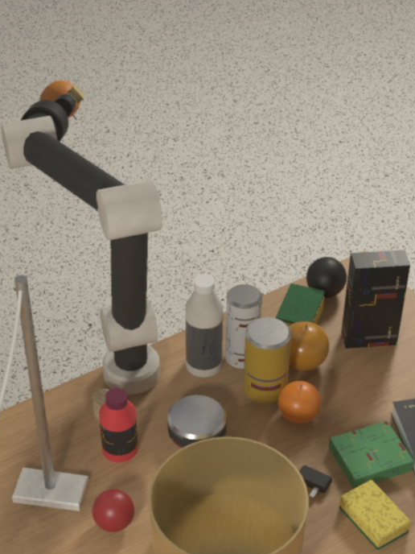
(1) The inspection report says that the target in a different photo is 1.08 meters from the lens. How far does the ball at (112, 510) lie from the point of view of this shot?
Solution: 1.46 meters
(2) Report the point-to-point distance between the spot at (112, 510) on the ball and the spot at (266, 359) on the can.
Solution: 0.32 meters
